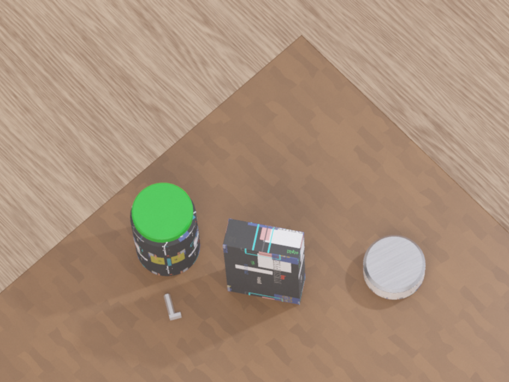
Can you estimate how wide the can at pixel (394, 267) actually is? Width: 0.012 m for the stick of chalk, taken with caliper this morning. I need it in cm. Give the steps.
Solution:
Depth ≈ 357.2 cm
Edges: (363, 267), (425, 267)
Size in pixels = 425 - 363 = 62 px
Focal length ≈ 2610 px
Real size = depth * size in pixels / focal length = 357.2 * 62 / 2610 = 8.5 cm
